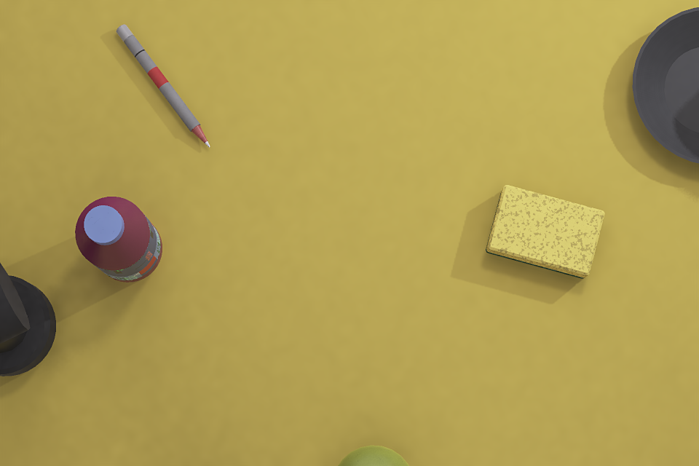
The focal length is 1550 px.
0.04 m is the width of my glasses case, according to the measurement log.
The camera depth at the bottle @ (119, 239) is 1.2 m.
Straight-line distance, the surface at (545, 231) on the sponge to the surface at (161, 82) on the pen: 0.4 m.
